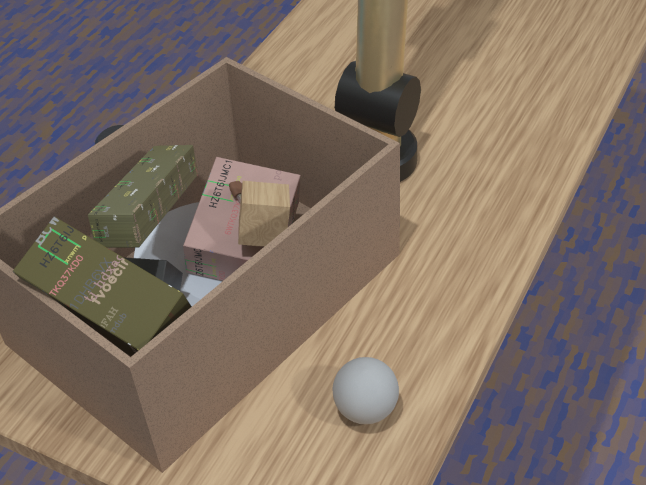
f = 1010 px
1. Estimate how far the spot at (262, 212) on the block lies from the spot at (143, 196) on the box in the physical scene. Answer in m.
approximately 0.129 m
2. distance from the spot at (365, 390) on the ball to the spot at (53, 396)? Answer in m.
approximately 0.34 m
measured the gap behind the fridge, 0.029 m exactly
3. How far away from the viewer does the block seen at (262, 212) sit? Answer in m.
approximately 1.049 m
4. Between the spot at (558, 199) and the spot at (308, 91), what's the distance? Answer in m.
approximately 0.392 m
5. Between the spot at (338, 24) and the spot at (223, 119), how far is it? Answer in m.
approximately 0.382 m
